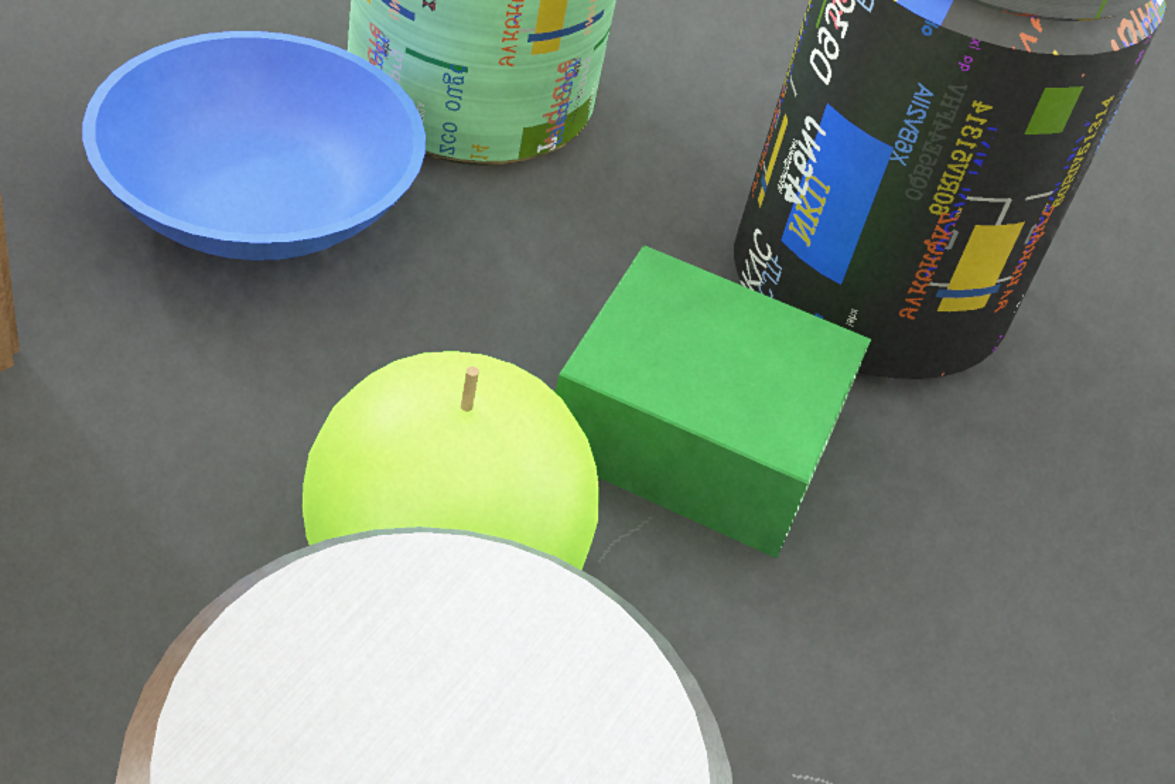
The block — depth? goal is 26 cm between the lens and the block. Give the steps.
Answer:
Actual size ≈ 5.9 cm
Edges: (580, 342), (823, 448)
Size in the image = √((823 − 580)² + (448 − 342)²) = 265 px
Focal length ≈ 1550 px
Distance = focal length × actual size ÷ size in the image = 1550 × 5.9 ÷ 265 = 34.5 cm
